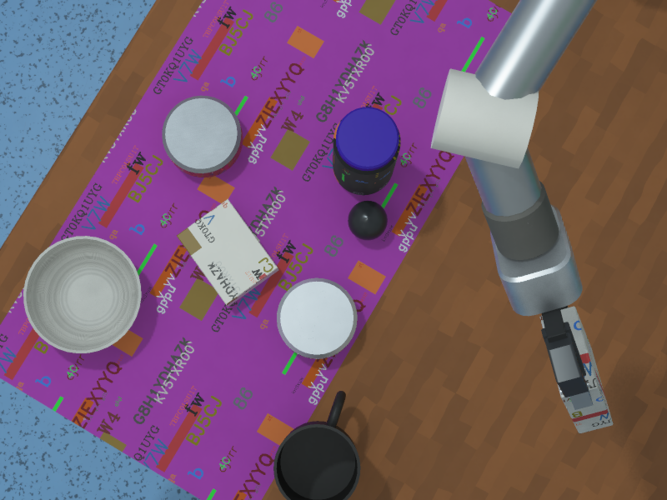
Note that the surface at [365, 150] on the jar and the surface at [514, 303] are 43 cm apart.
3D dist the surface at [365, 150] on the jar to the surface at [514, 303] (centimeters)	43
